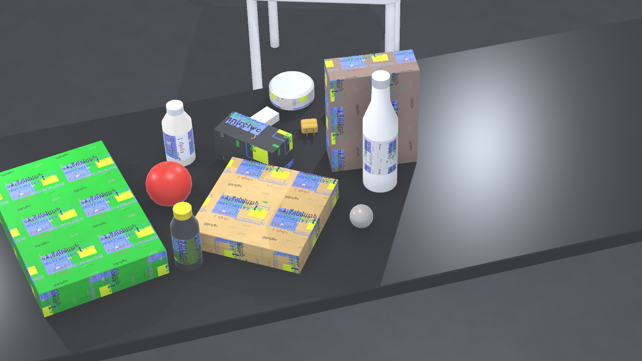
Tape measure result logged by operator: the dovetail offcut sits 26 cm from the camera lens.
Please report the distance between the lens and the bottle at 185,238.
~208 cm
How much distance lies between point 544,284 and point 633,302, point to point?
~22 cm
